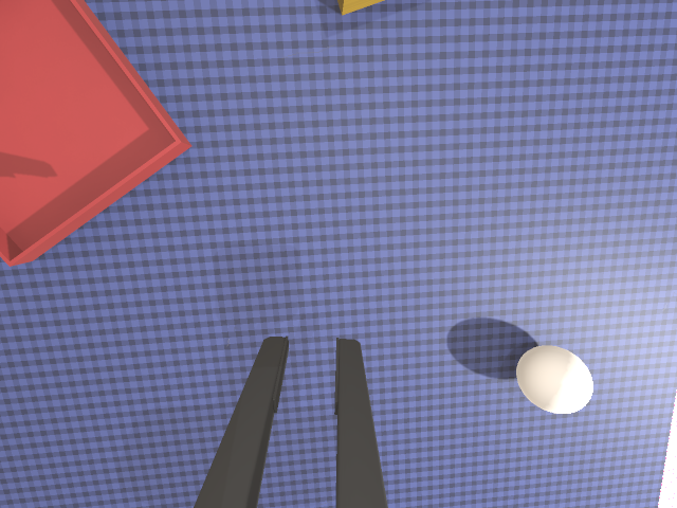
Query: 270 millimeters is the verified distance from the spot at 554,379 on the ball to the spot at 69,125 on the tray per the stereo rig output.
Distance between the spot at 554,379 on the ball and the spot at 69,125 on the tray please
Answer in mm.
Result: 270
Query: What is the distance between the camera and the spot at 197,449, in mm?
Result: 192
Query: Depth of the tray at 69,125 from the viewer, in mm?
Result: 153
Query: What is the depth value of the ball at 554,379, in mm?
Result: 163
